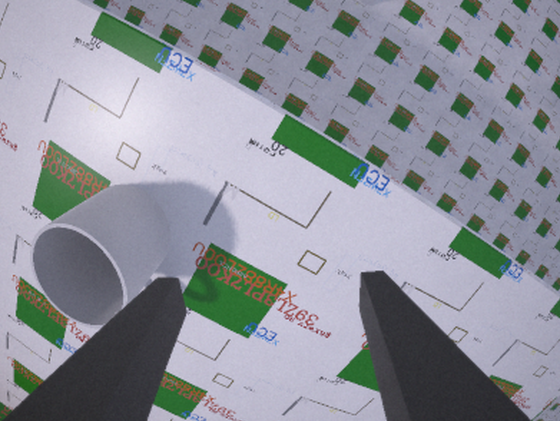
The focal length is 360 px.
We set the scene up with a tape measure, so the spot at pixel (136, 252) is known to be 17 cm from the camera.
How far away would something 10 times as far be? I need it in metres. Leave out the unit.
1.7
